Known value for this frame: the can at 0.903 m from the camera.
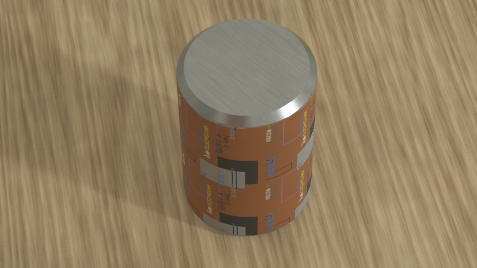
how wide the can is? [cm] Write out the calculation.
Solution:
Distance from the camera ~ 90.3 cm (from the question)
Opposite edges: (179, 127), (314, 127)
Size in pixels = 314 - 179 = 135 px
Focal length ~ 1400 px
Real size = distance from the camera * size in pixels / focal length = 90.3 * 135 / 1400 = 8.7 cm
